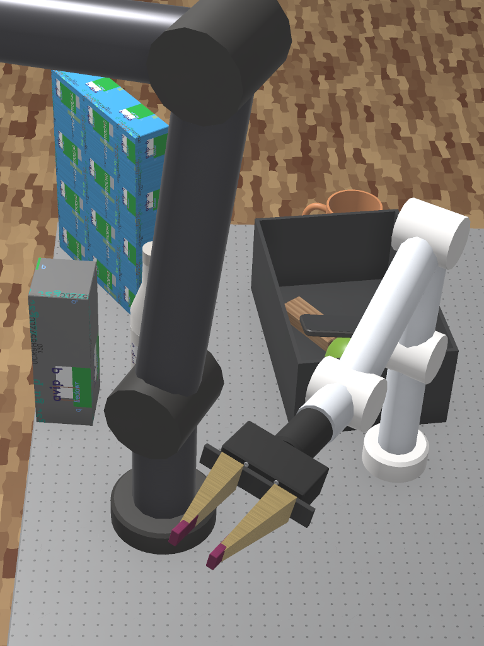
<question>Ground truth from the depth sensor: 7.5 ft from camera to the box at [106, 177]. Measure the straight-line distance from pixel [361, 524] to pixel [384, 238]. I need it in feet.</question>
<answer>1.9</answer>
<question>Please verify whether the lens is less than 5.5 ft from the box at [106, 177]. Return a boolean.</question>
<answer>False</answer>
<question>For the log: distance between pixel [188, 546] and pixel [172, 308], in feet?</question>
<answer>1.3</answer>
